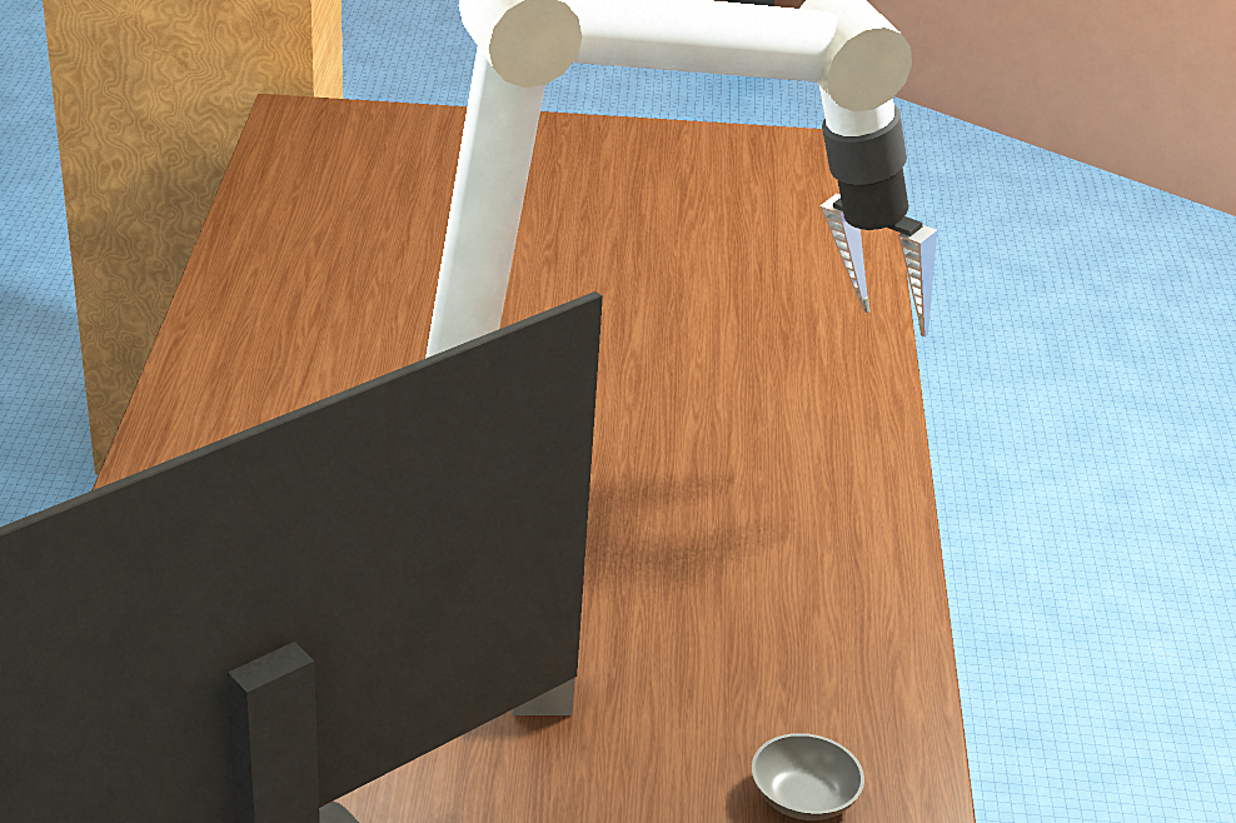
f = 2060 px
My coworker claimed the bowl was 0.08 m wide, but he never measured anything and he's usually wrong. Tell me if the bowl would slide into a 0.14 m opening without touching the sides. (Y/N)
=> Y
